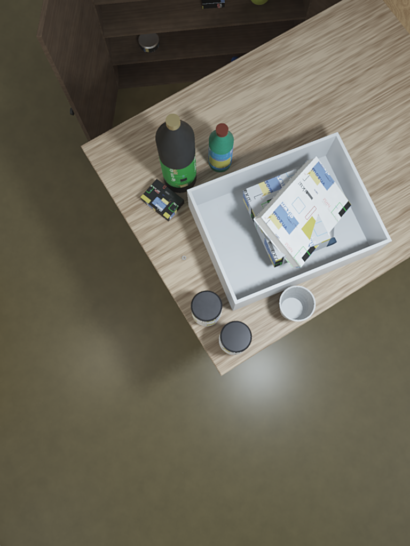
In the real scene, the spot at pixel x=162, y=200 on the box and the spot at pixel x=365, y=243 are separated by 537 millimeters, point to point.
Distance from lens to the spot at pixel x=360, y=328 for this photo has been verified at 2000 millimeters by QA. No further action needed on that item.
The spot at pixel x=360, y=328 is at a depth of 2000 millimeters.
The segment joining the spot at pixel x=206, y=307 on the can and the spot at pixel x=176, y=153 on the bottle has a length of 337 millimeters.
